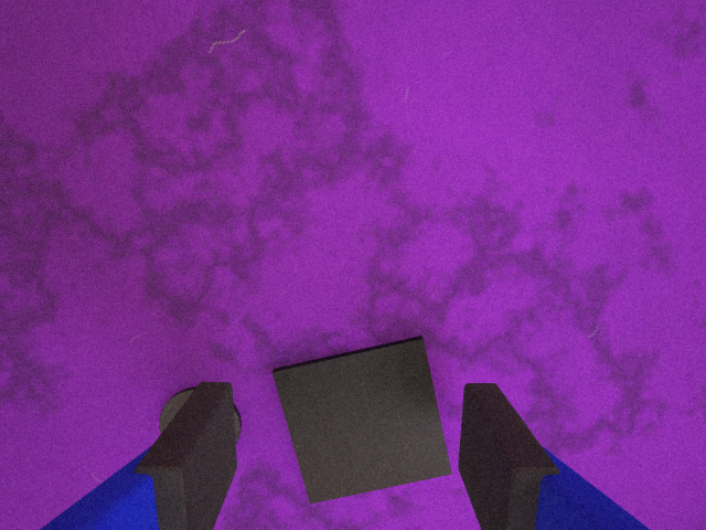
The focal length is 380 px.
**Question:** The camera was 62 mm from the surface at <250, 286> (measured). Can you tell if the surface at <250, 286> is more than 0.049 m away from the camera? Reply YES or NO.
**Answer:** YES

